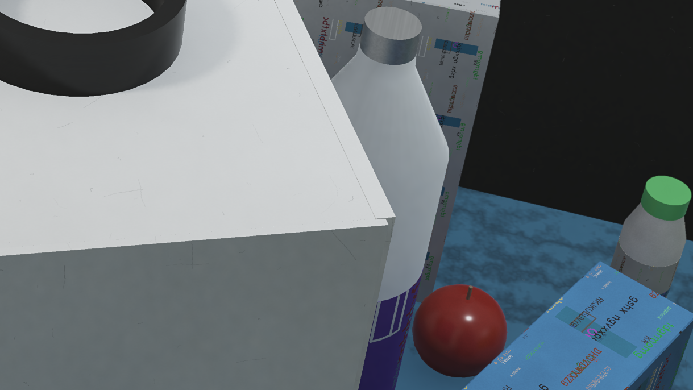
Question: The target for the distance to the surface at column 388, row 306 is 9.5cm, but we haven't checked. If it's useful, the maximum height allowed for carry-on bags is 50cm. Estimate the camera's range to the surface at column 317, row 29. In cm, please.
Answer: approximately 117.5cm

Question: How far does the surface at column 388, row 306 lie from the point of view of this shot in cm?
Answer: approximately 106.8cm

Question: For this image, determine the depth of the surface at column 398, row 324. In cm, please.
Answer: approximately 108.7cm

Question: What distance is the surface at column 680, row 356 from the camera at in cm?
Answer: approximately 105.7cm

